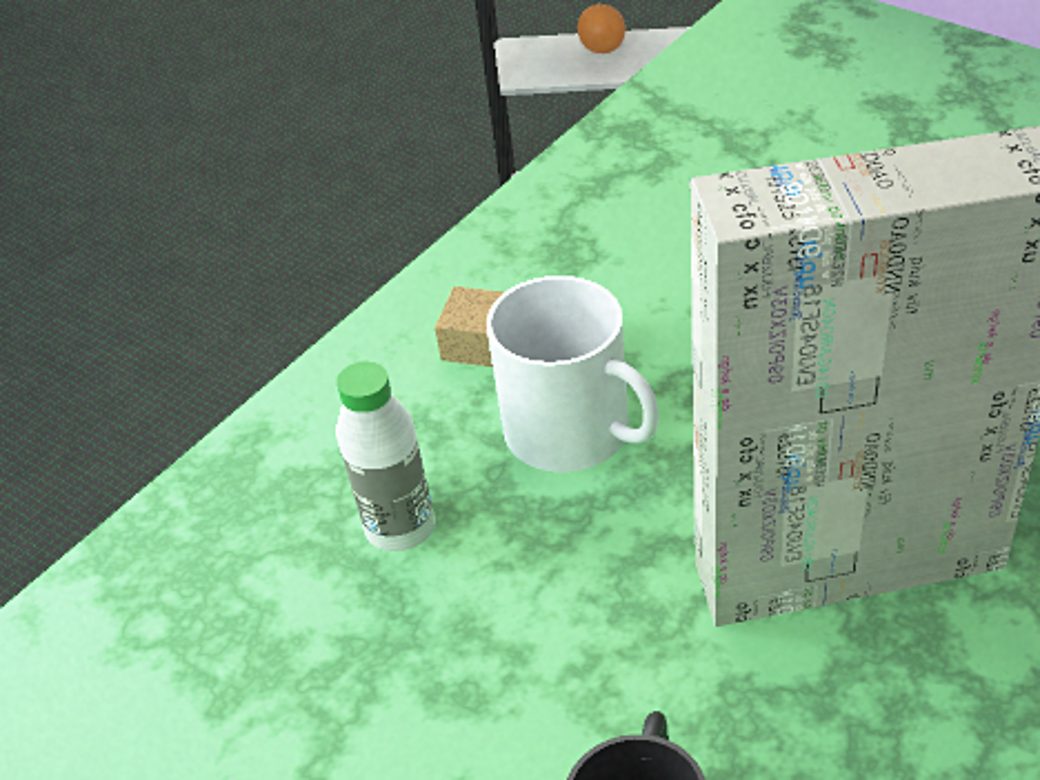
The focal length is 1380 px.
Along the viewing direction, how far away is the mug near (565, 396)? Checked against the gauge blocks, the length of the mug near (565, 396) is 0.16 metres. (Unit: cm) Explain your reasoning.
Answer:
Real span ≈ 16.0 cm, as given
Edges: (527, 283), (597, 463)
Apparent span = √((597 - 527)² + (463 - 283)²) = 193 px
Distance = focal length · real span / apparent span = 1380 · 16.0 / 193 = 114.4 cm
